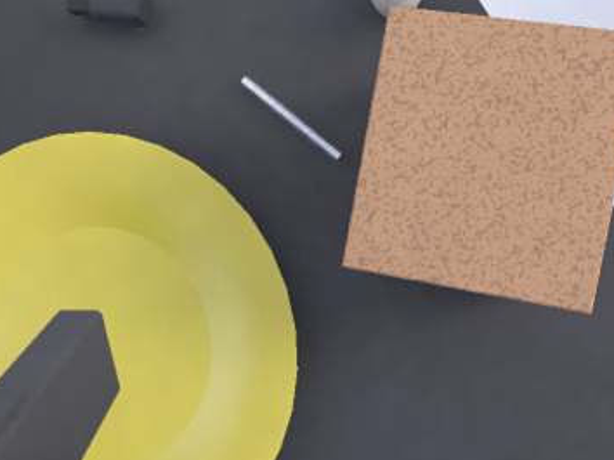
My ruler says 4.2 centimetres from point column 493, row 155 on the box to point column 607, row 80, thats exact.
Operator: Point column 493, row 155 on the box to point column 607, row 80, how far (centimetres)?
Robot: 4.2
